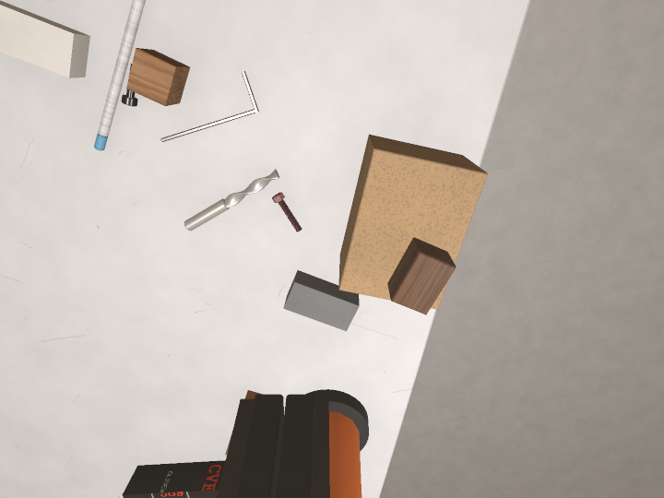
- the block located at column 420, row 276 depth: 278 millimetres
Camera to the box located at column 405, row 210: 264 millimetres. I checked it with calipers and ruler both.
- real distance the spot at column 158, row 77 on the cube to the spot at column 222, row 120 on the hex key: 51 millimetres
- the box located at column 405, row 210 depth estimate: 264 millimetres
